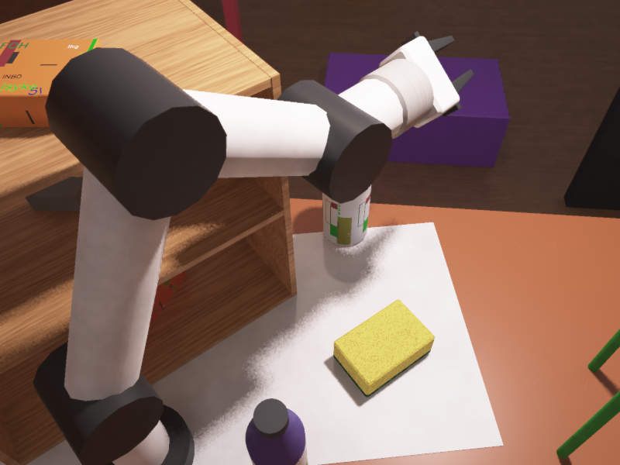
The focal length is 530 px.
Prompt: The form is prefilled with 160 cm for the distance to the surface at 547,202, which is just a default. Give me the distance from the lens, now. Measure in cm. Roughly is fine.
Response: around 188 cm

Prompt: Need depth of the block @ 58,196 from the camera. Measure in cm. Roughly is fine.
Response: around 57 cm

